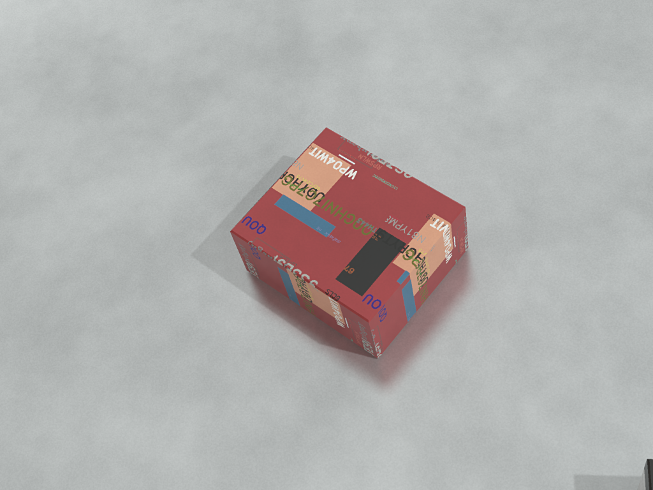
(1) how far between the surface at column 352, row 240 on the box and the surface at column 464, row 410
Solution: 8.9 centimetres
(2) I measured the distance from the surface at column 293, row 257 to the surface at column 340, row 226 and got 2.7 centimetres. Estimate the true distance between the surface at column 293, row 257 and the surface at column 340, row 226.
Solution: 2.7 centimetres
